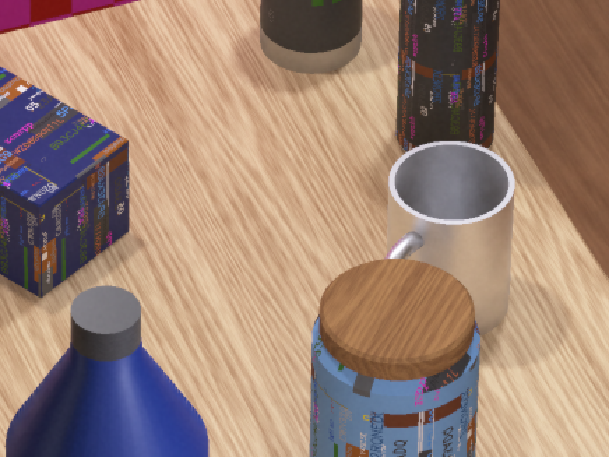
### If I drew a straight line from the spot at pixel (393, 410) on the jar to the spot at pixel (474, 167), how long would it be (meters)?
0.24m

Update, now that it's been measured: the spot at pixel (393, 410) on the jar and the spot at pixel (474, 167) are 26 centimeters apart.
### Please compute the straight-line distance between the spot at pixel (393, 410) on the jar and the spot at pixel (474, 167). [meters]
0.26m

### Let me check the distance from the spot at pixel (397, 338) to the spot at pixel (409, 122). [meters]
0.35m

